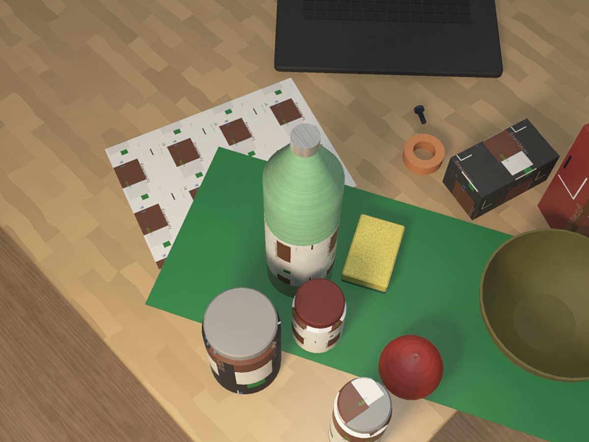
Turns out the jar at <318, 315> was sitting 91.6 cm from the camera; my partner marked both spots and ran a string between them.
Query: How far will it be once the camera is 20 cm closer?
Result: 71.6 cm
